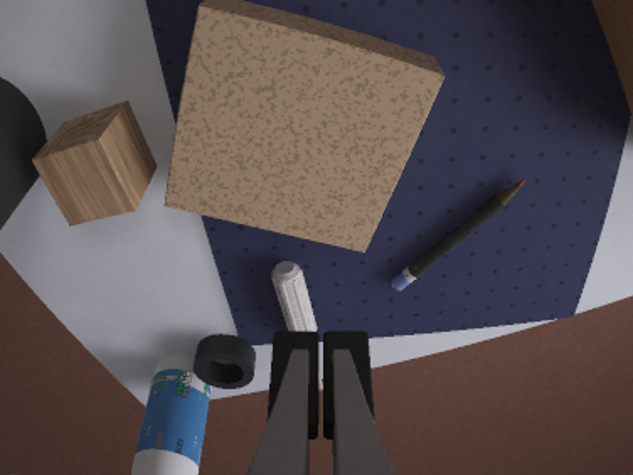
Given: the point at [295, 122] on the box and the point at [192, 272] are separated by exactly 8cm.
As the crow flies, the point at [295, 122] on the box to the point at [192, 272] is 8cm.
